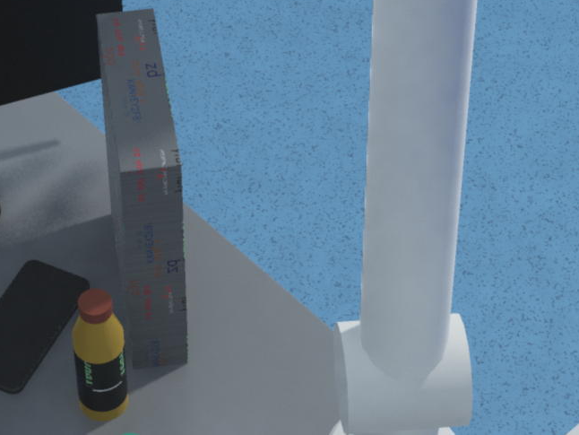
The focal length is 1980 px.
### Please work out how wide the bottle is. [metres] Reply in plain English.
Edge to edge, the bottle spans 0.04 meters.

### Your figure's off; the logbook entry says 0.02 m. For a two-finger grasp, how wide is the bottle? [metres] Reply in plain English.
Width-wise, the bottle comes in at 0.02 meters.

